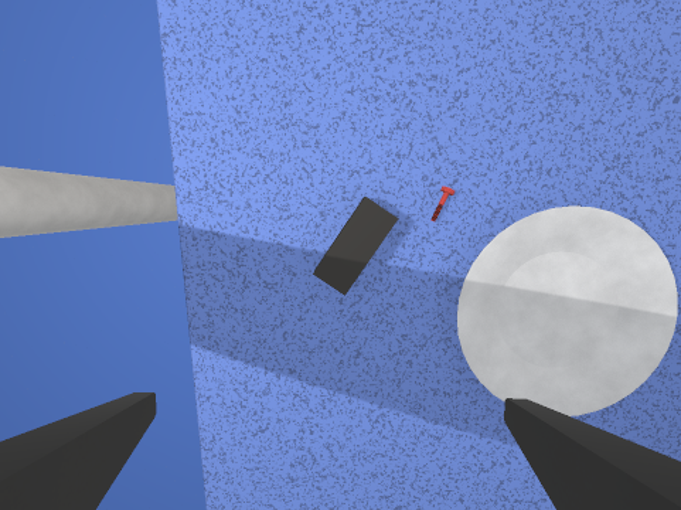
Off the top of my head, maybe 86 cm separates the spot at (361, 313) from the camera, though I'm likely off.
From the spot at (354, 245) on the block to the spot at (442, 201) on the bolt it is 10.6 cm.
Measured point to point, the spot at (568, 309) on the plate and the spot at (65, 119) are 150 cm apart.
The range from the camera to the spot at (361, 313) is 41.3 cm.
